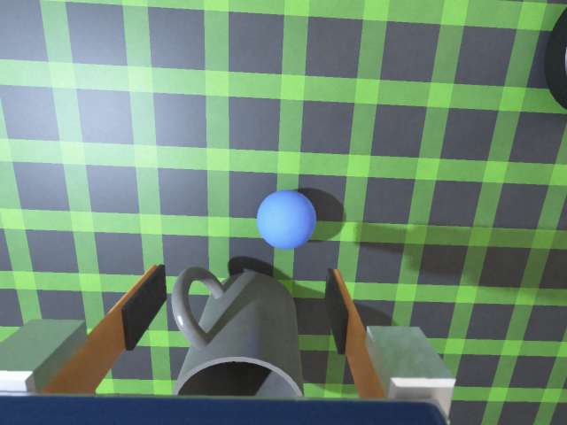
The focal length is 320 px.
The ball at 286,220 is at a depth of 0.21 meters.
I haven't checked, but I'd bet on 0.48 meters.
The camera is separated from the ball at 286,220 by 0.21 meters.
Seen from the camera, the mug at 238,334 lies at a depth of 0.19 meters.
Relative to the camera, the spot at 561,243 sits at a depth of 0.26 meters.
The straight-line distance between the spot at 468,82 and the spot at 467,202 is 0.09 meters.
